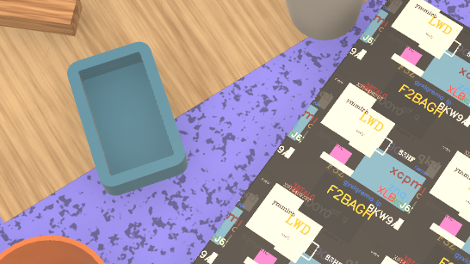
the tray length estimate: 98 mm
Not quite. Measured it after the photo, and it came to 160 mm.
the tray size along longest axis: 160 mm
